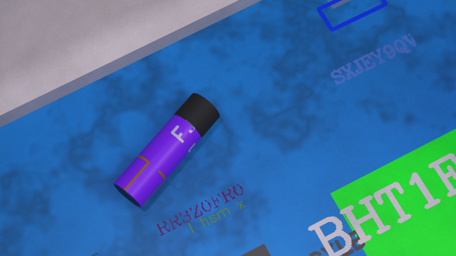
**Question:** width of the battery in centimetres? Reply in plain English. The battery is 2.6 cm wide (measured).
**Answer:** 2.6 cm

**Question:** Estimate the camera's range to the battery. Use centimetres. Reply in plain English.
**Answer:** 54.4 cm.

